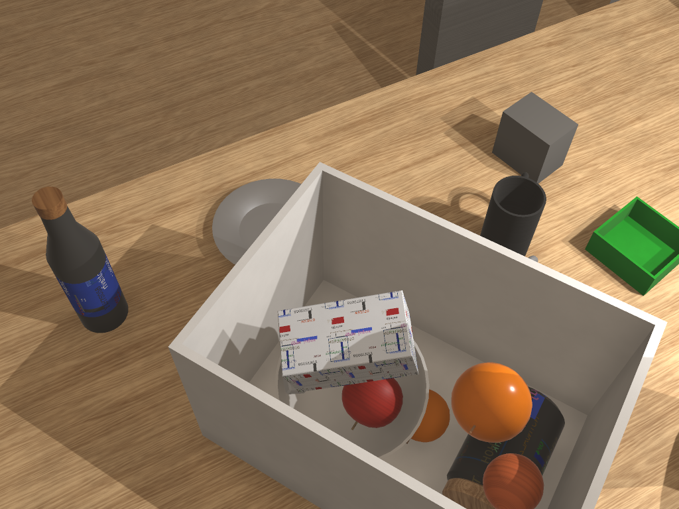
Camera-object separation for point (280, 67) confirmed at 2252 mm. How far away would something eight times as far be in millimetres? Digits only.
18016
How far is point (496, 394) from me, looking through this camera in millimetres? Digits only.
706
